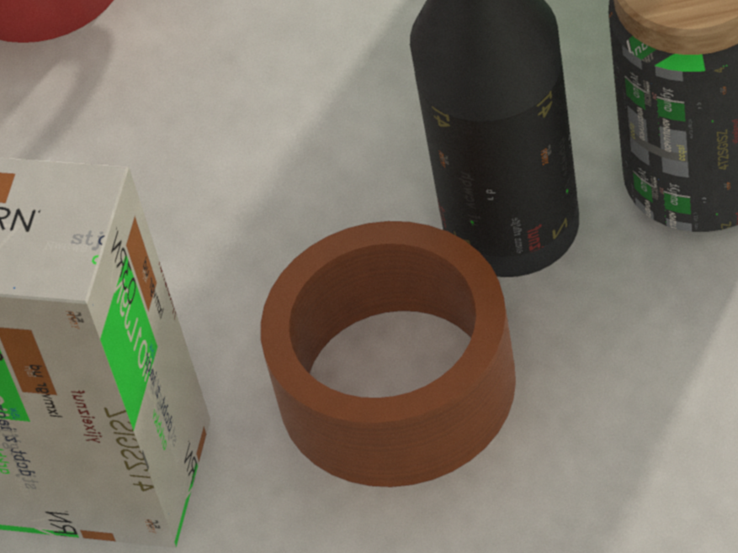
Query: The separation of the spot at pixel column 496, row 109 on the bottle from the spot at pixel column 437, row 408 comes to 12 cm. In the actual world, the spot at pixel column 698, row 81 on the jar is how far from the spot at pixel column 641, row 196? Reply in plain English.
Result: It comes to 9.2 cm.
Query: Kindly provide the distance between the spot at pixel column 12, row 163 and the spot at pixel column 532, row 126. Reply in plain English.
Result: It comes to 21.3 cm.
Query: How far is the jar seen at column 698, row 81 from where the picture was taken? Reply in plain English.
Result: It's 107.4 cm away.
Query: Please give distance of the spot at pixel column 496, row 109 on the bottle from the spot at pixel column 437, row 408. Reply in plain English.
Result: 12 cm, going by the figure you gave.
